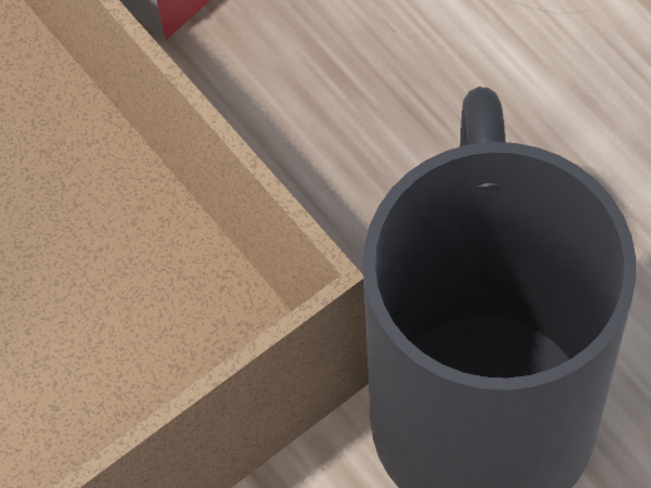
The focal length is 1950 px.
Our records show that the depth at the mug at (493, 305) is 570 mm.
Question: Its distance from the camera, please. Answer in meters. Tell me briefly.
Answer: It's 0.57 m away.

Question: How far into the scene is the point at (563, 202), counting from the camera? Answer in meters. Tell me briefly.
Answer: It's 0.497 m away.

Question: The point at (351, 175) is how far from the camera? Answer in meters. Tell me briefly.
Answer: Depth: 0.604 m.

